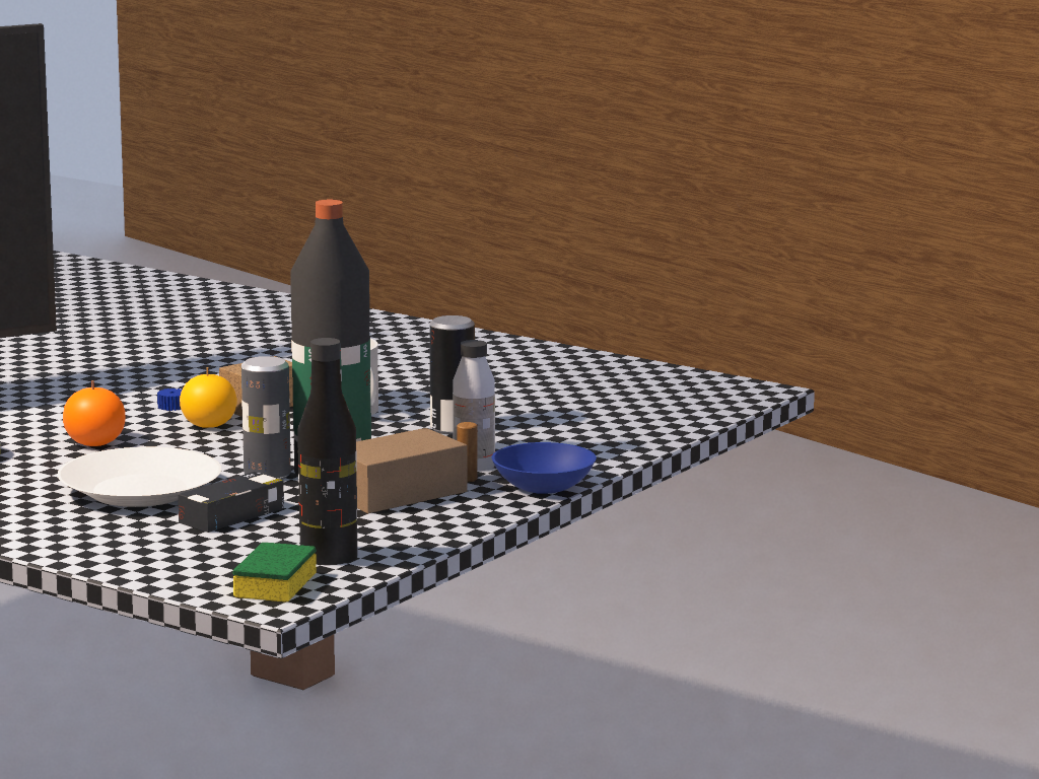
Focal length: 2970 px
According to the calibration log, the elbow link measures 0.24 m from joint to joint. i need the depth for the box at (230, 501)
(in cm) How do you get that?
Real size ≈ 12.2 cm
Opposite edges: (178, 517), (283, 486)
Size in pixels = √((283 - 178)² + (517 - 486)²) = 109 px
Depth = focal length × real size / size in pixels = 2970 × 12.2 / 109 = 332.4 cm
